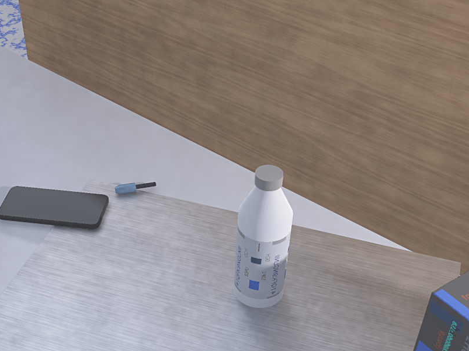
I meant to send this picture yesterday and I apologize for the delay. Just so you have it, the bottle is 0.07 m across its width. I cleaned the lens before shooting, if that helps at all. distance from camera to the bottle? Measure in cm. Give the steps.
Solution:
Real span = 7.0 cm (given)
Edge pixels: (237, 234), (290, 238)
Apparent span = √((290 − 237)² + (238 − 234)²) = 53 px
Focal length ≈ 720 px
Distance from the camera = focal length × real span / apparent span = 720 × 7.0 / 53 = 95.1 cm
